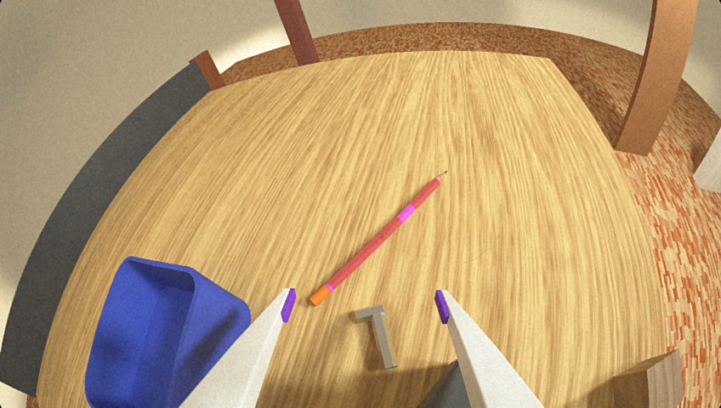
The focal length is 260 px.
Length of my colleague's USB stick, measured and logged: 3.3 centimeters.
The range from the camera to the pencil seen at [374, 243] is 17.7 centimeters.
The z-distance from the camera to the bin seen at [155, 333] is 16.6 centimeters.
